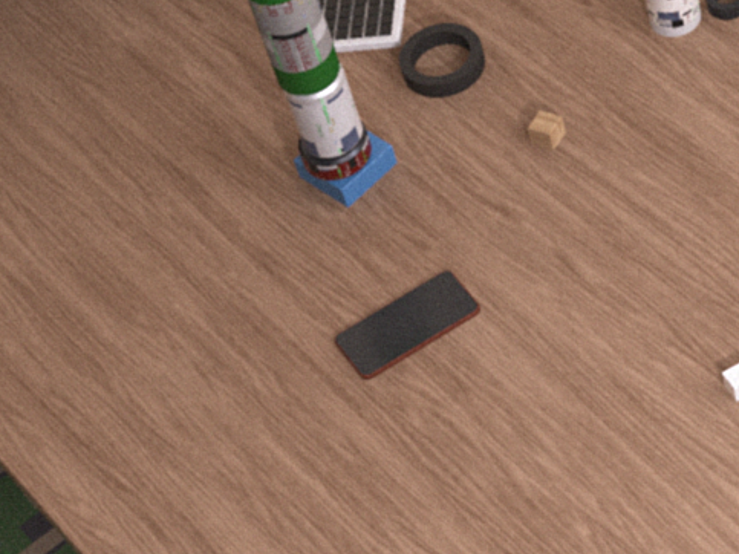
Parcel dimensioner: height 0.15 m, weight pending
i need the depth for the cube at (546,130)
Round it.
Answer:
3 m
